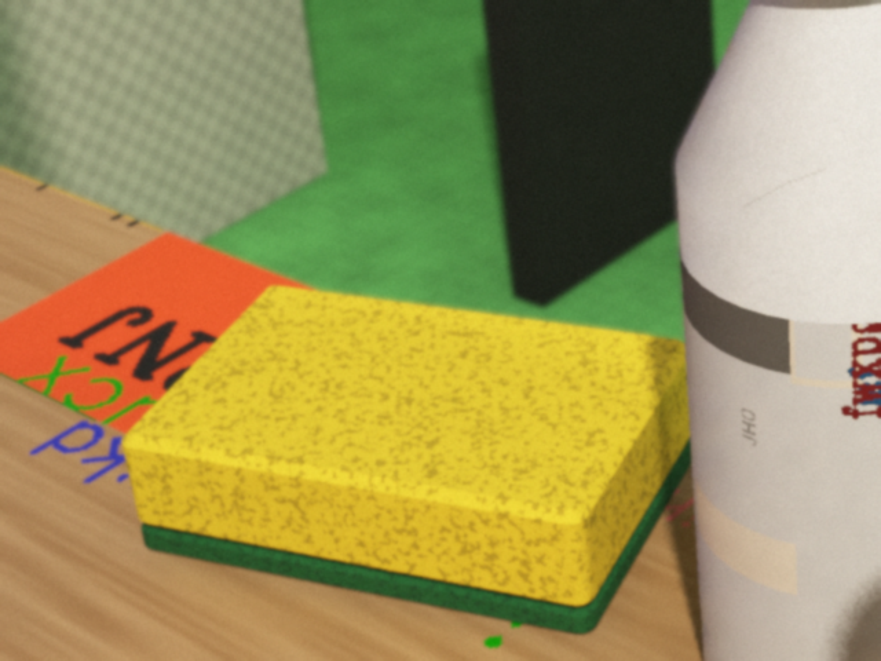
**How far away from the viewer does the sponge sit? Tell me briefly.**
Around 41.6 centimetres.

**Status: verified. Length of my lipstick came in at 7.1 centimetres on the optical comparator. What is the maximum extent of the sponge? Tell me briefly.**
Roughly 11.2 centimetres at its longest.

